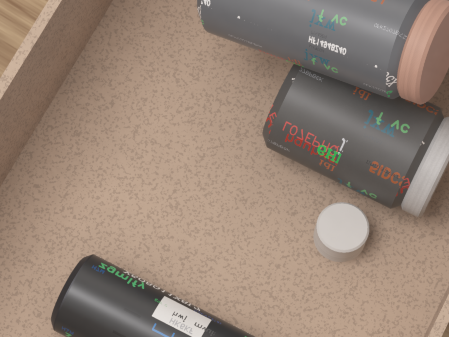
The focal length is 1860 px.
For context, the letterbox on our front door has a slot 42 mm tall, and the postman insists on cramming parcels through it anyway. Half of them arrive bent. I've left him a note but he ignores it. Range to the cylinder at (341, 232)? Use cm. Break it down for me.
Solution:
Physical size ≈ 3.3 cm
Endpoints: (316, 224), (366, 240)
Size in pixels = √((366 - 316)² + (240 - 224)²) = 52 px
Depth = focal length × physical size / size in pixels = 1860 × 3.3 / 52 = 118.0 cm
